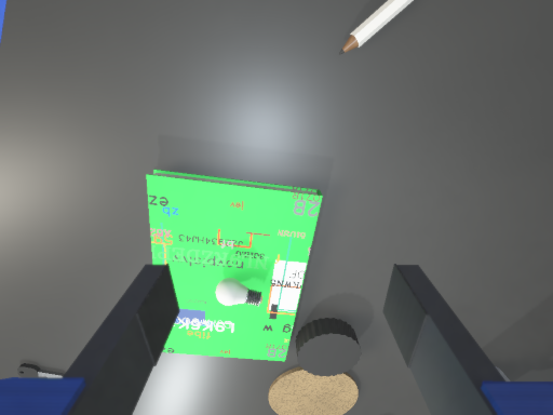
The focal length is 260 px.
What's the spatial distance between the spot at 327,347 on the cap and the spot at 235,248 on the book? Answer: approx. 13.2 centimetres
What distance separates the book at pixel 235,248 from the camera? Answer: approx. 19.7 centimetres
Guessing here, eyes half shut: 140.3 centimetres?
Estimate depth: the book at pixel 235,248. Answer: approx. 19.7 centimetres
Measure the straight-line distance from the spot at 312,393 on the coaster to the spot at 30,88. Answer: approx. 36.8 centimetres
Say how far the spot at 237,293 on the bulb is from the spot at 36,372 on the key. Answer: approx. 25.4 centimetres
